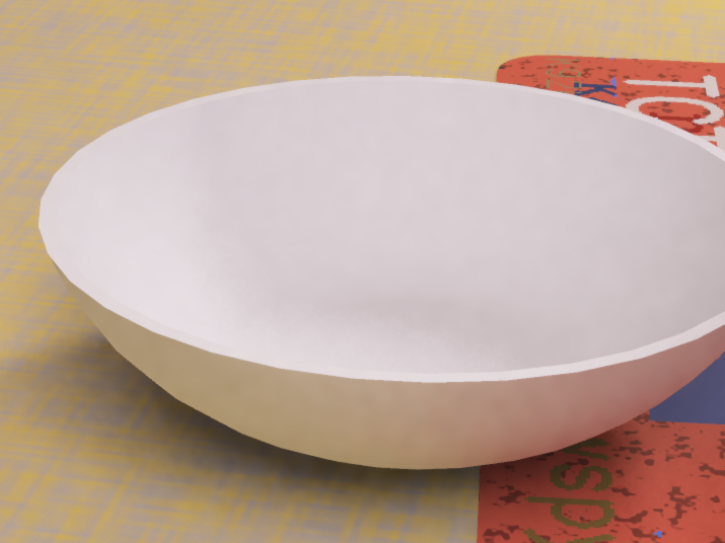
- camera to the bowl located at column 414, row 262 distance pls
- Maybe 0.457 m.
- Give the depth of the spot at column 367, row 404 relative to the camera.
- 0.348 m or so.
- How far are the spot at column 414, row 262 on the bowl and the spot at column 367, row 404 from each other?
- Close to 0.112 m.
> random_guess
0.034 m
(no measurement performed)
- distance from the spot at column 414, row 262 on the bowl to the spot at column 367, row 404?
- About 0.112 m, straight-line.
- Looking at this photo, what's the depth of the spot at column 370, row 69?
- It's 0.585 m away.
